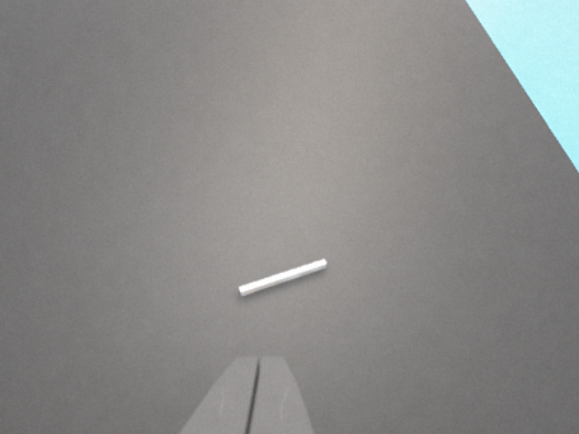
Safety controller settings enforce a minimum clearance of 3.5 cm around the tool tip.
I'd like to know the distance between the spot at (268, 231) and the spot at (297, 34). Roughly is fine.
~21 cm
